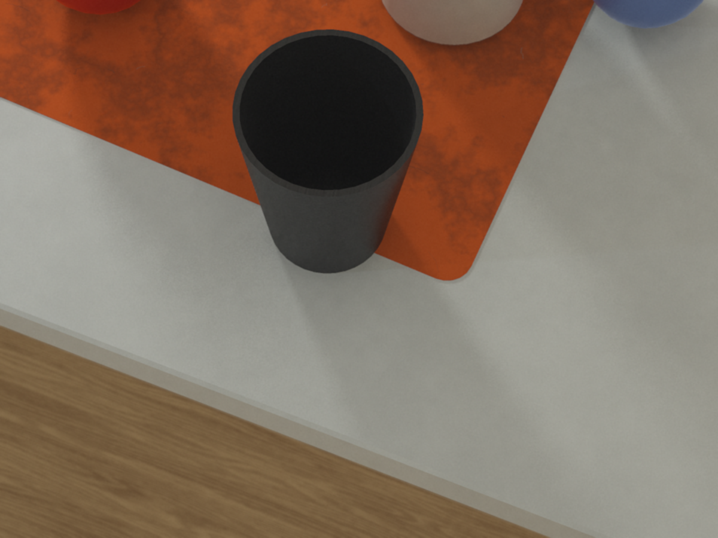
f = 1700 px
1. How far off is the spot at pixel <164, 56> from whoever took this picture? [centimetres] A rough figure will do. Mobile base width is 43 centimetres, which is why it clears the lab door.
84 centimetres
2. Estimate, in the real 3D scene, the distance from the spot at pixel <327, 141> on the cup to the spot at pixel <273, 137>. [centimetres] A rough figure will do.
3 centimetres
